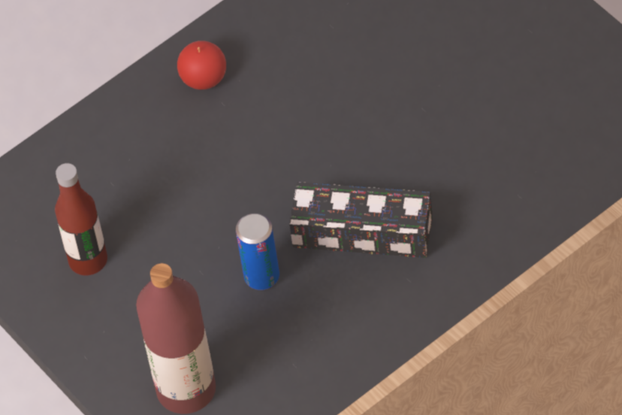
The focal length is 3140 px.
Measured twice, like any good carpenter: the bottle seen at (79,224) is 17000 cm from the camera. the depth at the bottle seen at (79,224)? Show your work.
17000 cm can't be right, so I'll go by the picture.
Real span ≈ 5.7 cm
Edges: (59, 224), (96, 214)
Span in pixels = √((96 − 59)² + (224 − 214)²) = 38 px
Depth = focal length × real span / span in pixels = 3140 × 5.7 / 38 = 471.0 cm
